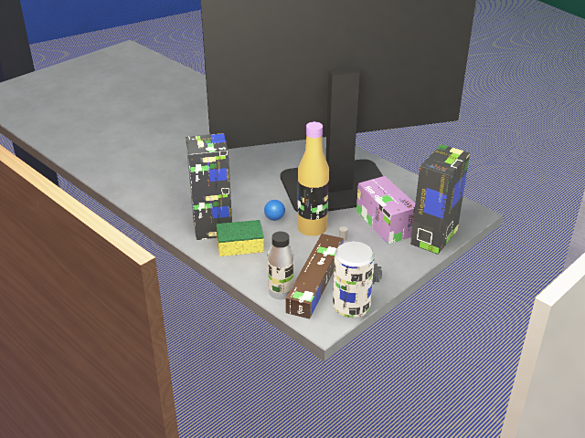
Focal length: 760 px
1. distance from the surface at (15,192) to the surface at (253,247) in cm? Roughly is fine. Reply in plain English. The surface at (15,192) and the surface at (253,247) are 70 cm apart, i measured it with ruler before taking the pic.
In the real scene, the surface at (15,192) and the surface at (253,247) are separated by 70 cm, point to point.
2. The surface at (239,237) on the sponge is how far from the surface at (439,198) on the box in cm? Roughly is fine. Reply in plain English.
The Euclidean distance from the surface at (439,198) on the box to the surface at (239,237) on the sponge measures 50 cm.
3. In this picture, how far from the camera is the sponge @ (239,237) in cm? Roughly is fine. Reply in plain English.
The sponge @ (239,237) is at a depth of 190 cm.
